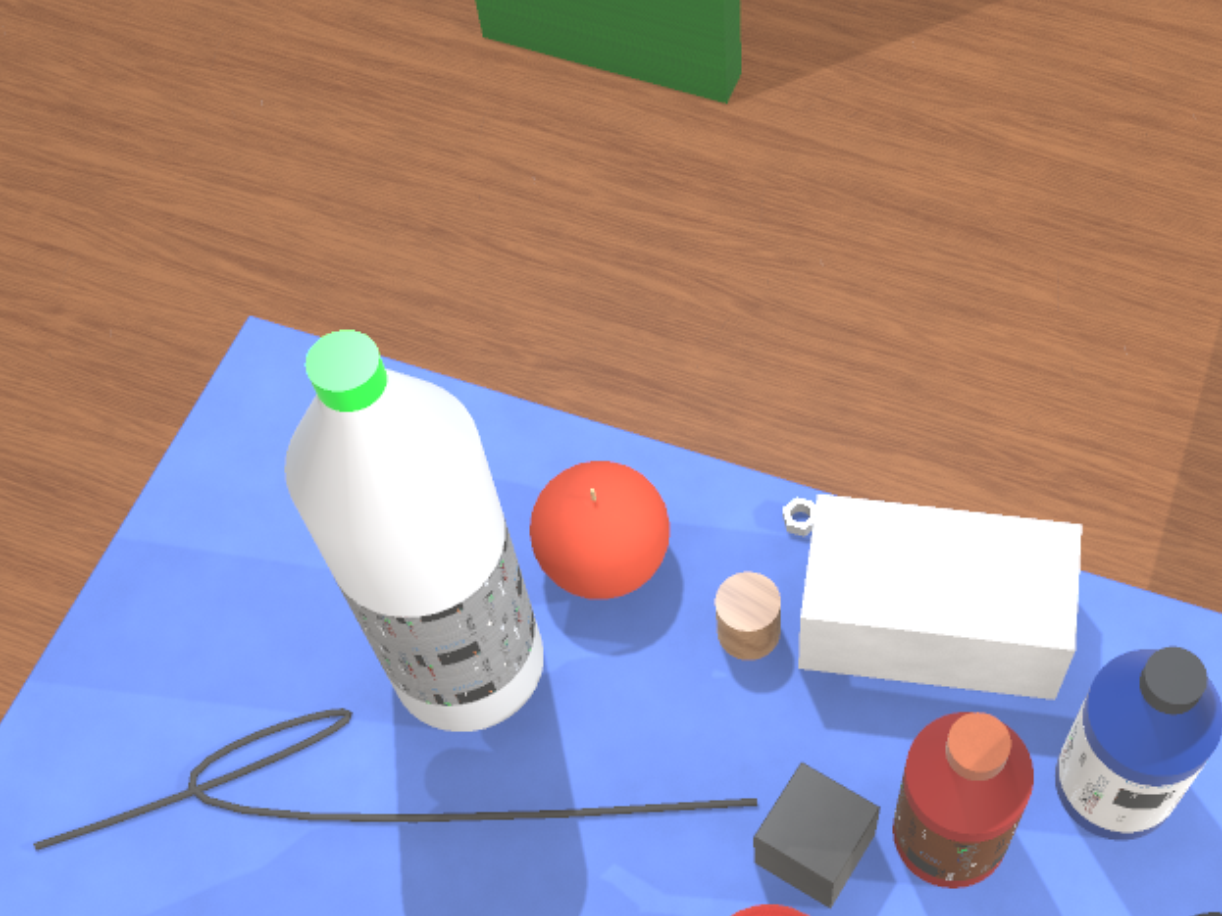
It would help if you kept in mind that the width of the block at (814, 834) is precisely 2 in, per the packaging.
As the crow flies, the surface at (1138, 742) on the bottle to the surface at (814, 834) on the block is 6.7 in.
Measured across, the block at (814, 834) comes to 2 in.
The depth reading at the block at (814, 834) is 32.6 in.
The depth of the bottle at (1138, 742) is 30.6 in.
